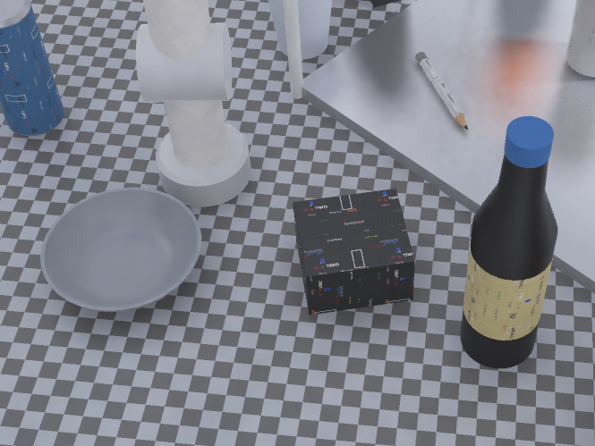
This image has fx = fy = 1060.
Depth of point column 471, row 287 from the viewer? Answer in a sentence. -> Relative to the camera, point column 471, row 287 sits at a depth of 77 cm.
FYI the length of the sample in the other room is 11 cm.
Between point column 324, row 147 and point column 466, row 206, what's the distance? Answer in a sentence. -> A straight line from point column 324, row 147 to point column 466, row 206 would be 14.8 cm long.
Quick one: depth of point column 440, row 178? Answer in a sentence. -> The range from the camera to point column 440, row 178 is 93.4 cm.
